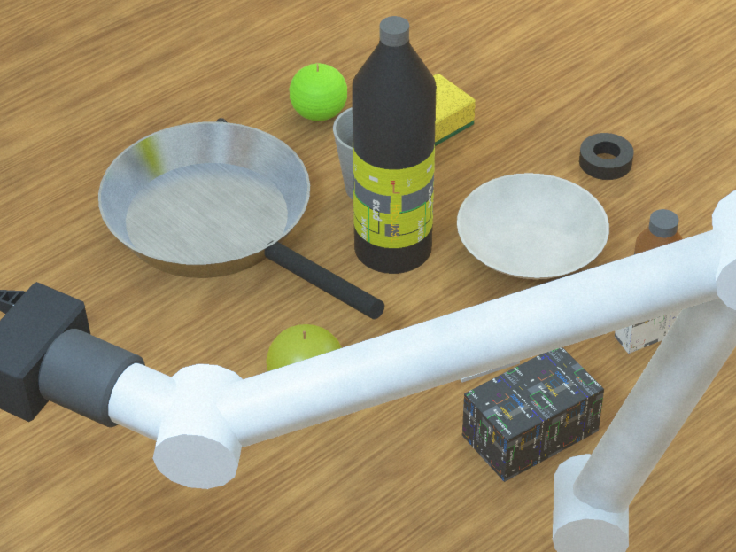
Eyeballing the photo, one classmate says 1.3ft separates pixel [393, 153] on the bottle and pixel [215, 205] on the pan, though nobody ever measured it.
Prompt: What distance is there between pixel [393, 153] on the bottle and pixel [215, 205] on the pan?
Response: 0.9ft

